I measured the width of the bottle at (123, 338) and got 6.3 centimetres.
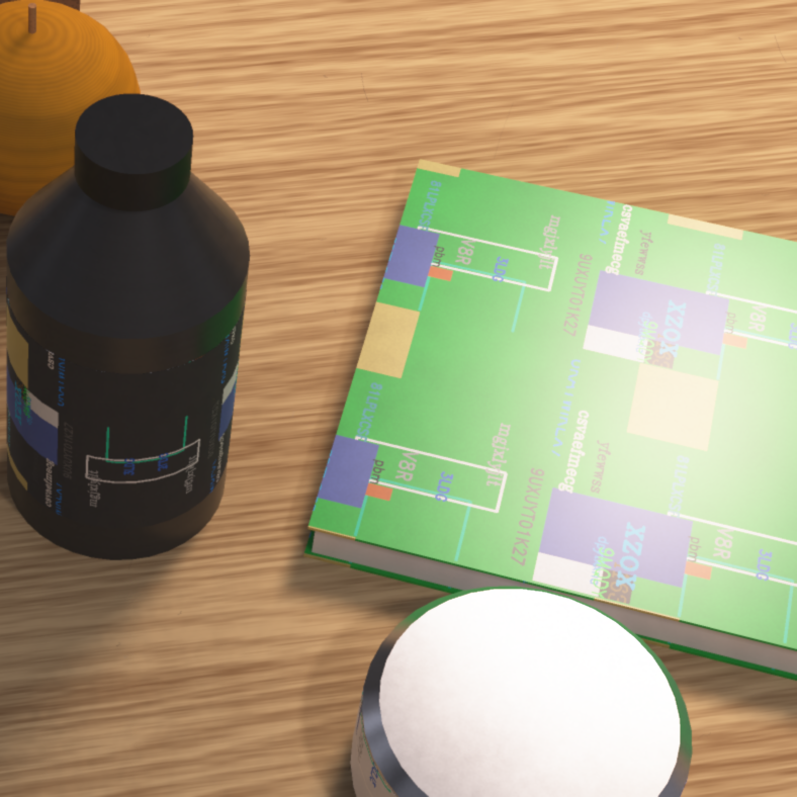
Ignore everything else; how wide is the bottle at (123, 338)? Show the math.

Physical size = 6.3 cm (given)
No estimate is needed, so the answer is 6.3 cm.
